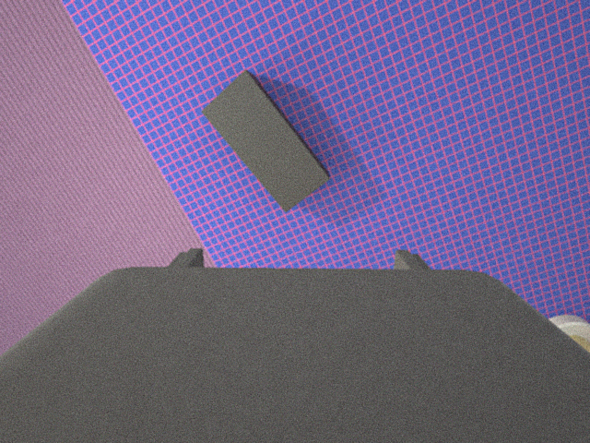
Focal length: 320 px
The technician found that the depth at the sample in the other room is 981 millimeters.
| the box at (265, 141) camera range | 374 millimeters |
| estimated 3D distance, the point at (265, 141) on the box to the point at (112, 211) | 1336 millimeters |
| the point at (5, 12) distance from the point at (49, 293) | 1231 millimeters |
